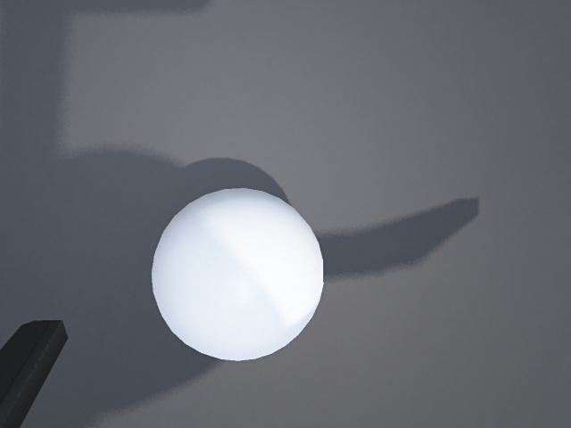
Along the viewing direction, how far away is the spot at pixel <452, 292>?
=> That's 0.147 m.
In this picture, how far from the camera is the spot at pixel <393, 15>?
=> The spot at pixel <393, 15> sits about 0.125 m away.
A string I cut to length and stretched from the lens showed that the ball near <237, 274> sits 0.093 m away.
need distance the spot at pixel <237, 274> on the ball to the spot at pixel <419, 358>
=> 0.084 m
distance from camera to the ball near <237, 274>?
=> 0.093 m.
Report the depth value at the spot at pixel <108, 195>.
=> That's 0.123 m.
